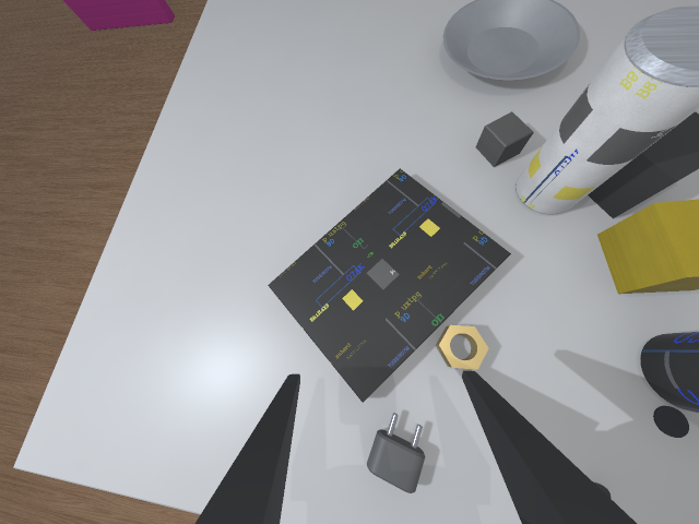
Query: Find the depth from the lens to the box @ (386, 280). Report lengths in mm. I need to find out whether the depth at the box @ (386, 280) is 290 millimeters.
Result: Approximately 227 millimeters
